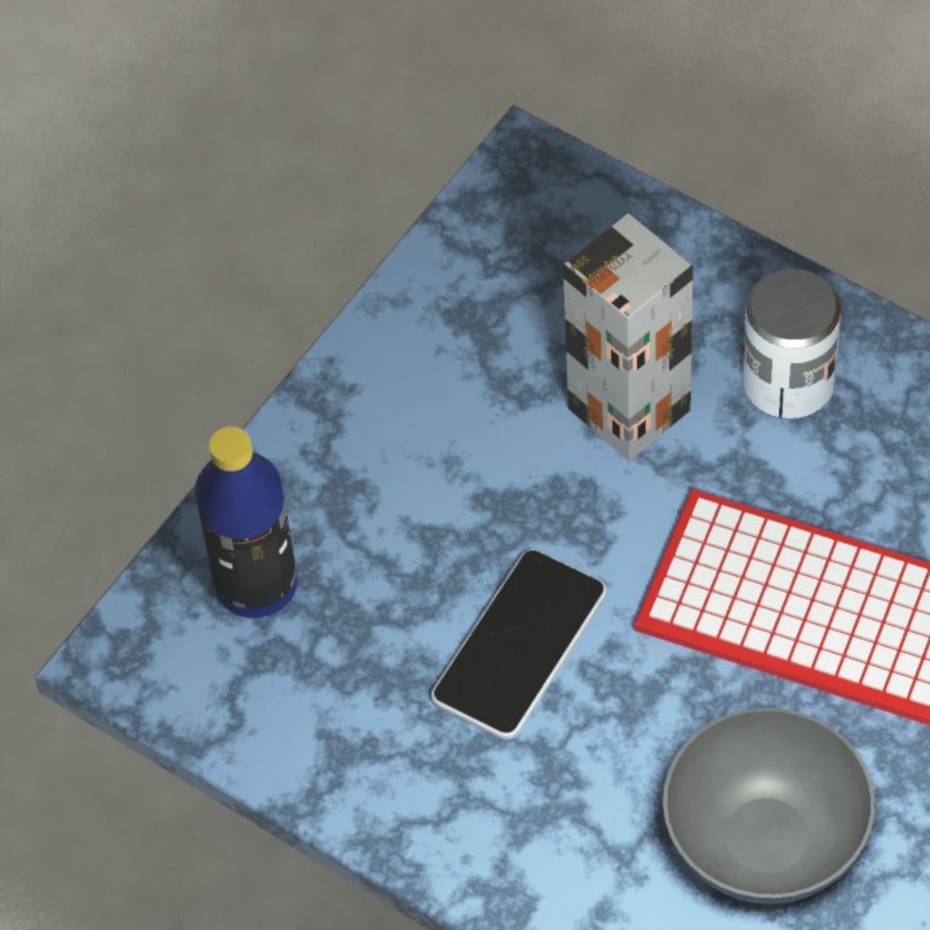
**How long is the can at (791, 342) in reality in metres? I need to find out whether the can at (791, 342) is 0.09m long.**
0.12m

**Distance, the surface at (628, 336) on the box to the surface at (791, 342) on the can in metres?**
0.15m

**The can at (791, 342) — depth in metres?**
2.76m

